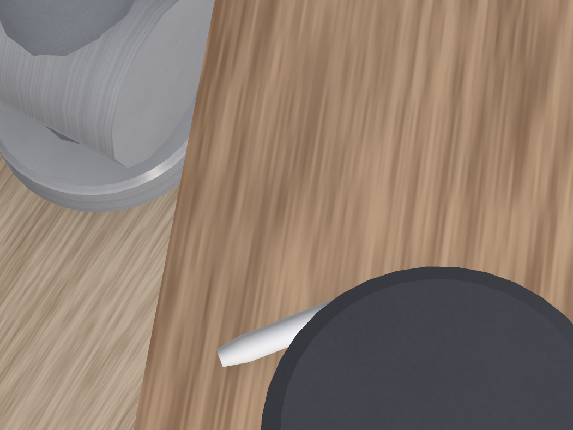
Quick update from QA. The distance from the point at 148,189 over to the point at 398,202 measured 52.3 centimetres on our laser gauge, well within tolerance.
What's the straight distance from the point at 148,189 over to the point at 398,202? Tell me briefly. The stated value is 52.3 centimetres.
